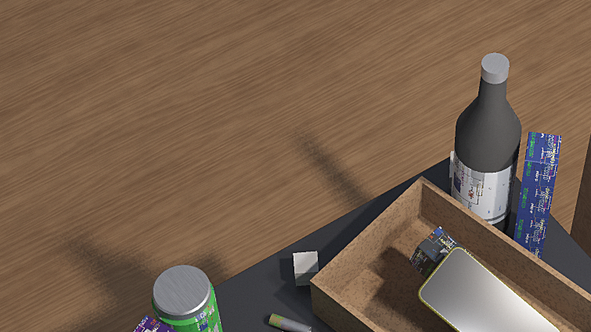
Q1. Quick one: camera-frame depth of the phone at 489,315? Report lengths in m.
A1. 1.45 m

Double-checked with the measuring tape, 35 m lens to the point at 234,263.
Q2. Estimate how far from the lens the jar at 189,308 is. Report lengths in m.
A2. 1.43 m

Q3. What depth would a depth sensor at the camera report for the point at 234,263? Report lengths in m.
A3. About 2.71 m, going by the photo. Is 35 m a typo?

